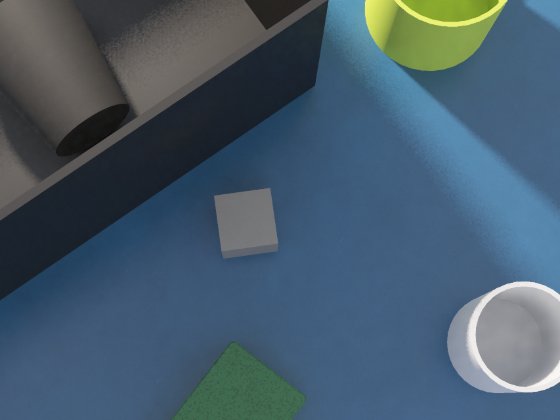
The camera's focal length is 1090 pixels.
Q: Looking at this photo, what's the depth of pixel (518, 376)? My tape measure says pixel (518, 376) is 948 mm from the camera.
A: 948 mm
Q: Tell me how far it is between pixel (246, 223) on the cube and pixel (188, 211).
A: approx. 75 mm
